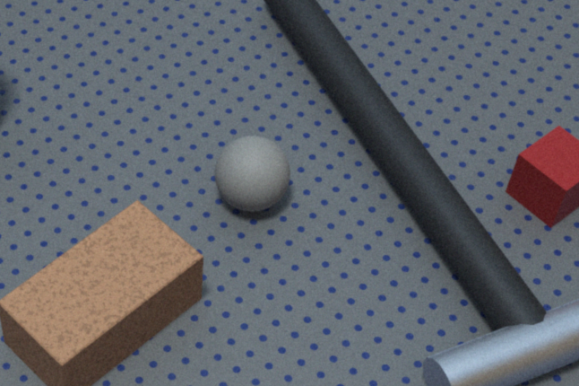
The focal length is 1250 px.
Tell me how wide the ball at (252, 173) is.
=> About 3.9 cm
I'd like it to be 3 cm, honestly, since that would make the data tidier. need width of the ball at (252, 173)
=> About 3.9 cm
